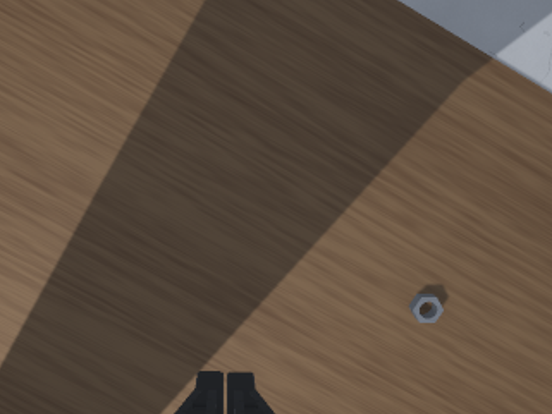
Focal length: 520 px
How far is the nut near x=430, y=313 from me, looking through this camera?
266 millimetres
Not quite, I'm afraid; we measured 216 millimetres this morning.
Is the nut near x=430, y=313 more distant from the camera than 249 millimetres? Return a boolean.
False
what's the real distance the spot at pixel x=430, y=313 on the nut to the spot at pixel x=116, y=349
129 millimetres
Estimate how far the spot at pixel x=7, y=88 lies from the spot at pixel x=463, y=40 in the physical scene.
171 millimetres
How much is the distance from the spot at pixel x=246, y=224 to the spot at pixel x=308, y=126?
44 millimetres
